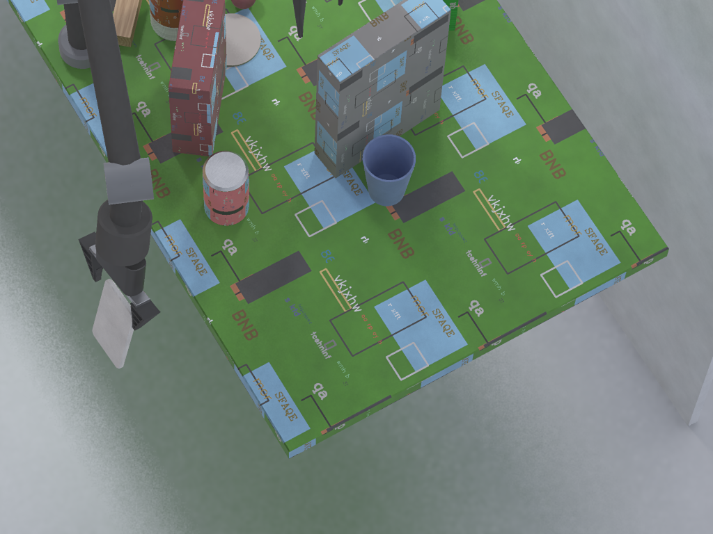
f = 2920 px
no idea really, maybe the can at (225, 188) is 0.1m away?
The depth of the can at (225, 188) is 4.18m.
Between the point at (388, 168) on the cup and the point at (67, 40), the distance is 0.52m.
